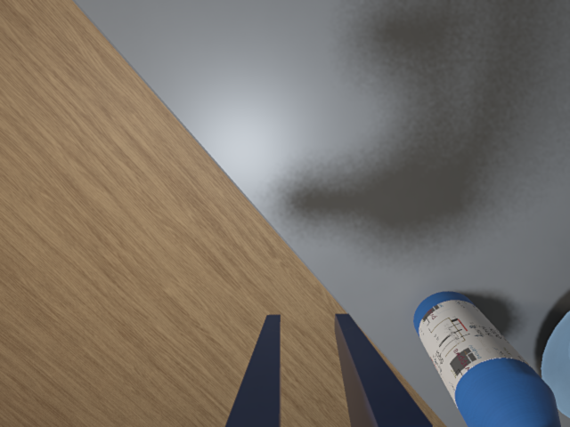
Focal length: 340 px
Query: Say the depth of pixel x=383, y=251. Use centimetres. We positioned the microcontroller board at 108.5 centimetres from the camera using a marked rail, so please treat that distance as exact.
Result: 29
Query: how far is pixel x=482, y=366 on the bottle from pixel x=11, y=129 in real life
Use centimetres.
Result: 150.8
